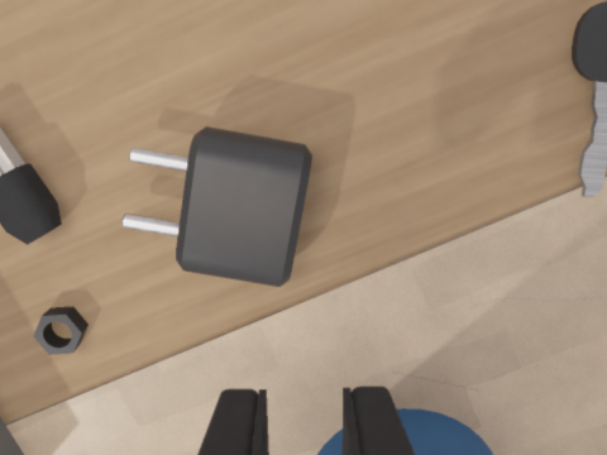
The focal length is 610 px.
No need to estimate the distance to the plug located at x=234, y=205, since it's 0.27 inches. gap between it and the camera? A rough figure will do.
Roughly 6 inches. The 0.27 inches figure must have the wrong number or unit.
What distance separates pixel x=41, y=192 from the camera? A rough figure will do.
About 7 inches
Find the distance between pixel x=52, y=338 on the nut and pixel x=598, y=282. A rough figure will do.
About 7 inches
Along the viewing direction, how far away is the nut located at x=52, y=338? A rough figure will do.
About 7 inches
